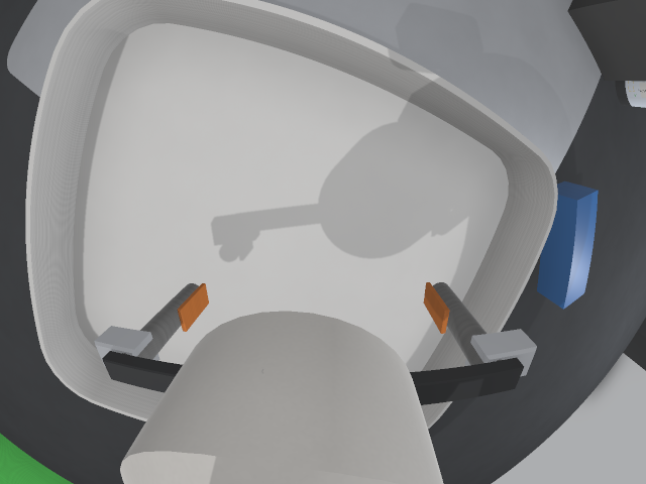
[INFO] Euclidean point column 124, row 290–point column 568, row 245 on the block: 34 cm
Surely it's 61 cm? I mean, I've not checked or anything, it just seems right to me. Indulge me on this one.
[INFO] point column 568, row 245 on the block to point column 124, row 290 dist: 34 cm
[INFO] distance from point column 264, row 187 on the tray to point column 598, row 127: 33 cm
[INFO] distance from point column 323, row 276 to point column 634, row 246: 51 cm
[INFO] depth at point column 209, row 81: 13 cm
